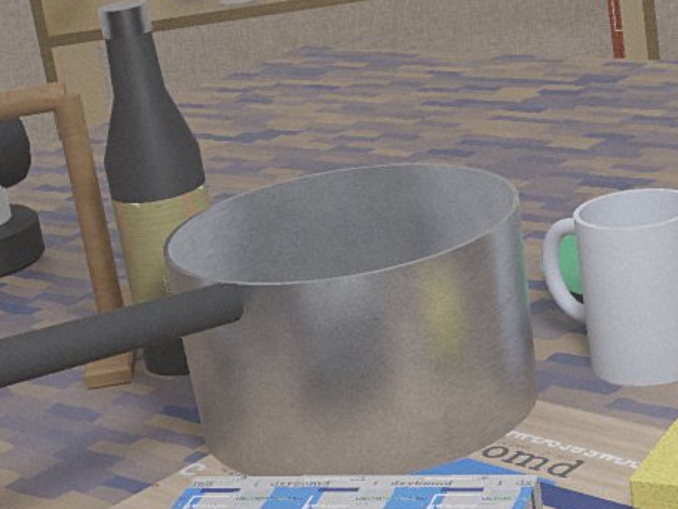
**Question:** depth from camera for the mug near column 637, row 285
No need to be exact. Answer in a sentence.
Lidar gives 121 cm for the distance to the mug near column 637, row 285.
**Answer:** It's 121 cm, as stated.

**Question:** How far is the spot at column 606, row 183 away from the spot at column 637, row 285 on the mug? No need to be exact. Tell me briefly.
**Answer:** Straight line: 47 cm.

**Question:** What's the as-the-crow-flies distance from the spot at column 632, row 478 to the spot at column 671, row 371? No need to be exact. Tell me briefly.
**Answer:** Straight line: 20 cm.

